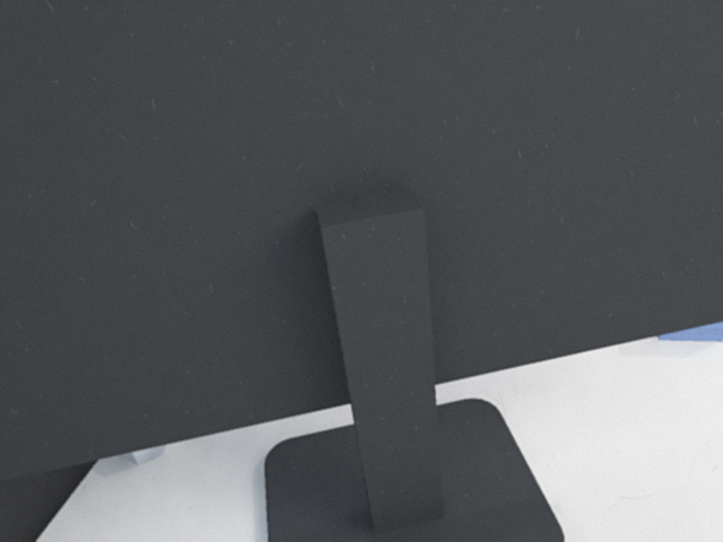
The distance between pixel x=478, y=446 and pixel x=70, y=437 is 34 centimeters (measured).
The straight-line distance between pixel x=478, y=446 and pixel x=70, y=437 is 34 centimeters.
